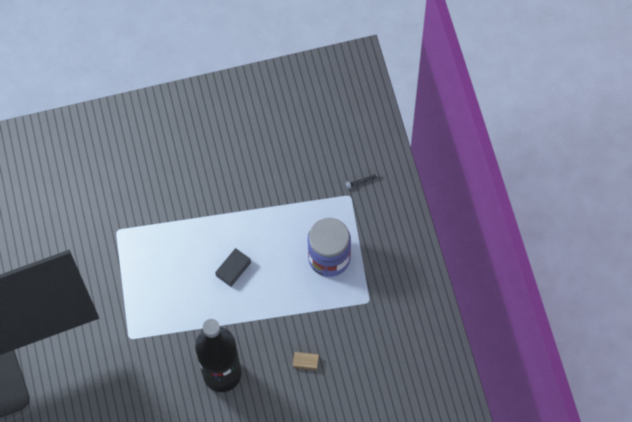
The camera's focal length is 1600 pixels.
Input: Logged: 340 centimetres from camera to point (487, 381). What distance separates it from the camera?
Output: 340 centimetres
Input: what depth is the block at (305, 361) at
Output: 286 centimetres
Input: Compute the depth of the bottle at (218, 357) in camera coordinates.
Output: 268 centimetres
